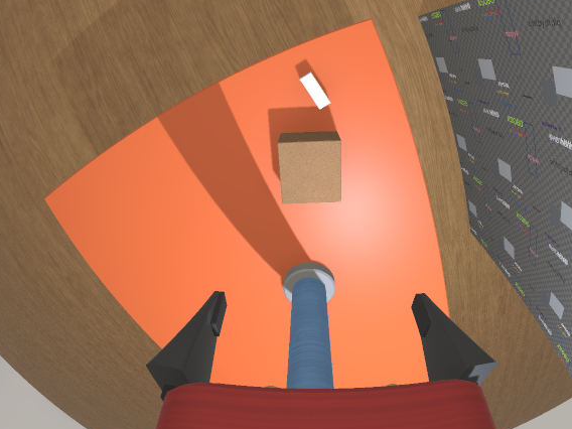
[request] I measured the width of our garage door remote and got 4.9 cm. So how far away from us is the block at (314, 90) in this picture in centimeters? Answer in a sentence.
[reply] Seen from the camera, the block at (314, 90) lies at a depth of 36.2 cm.
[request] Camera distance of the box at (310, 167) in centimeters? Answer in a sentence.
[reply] The depth of the box at (310, 167) is 37.9 cm.
